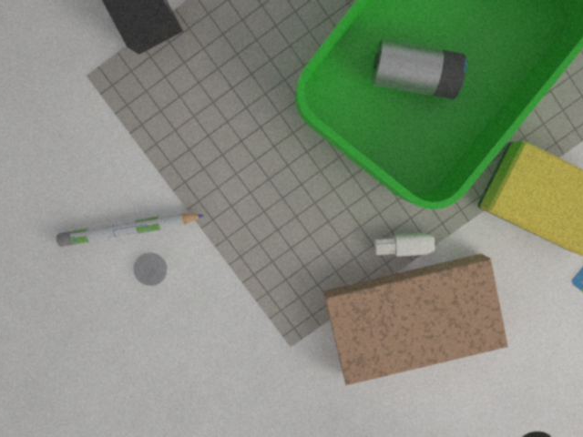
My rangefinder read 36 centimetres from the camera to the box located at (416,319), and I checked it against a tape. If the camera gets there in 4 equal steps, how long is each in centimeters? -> 9 centimetres
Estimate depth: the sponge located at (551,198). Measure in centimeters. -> about 34.7 centimetres
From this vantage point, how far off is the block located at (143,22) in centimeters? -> about 32.5 centimetres
